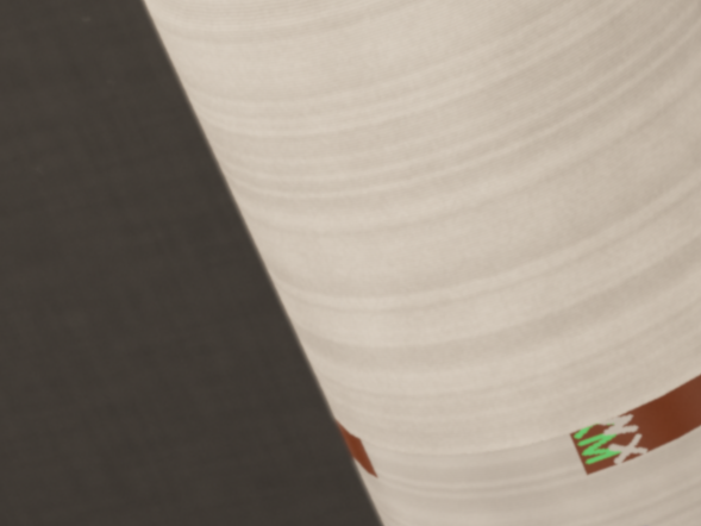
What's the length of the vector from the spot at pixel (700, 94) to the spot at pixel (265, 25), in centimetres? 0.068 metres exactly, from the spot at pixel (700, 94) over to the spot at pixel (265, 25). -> 6.8 cm
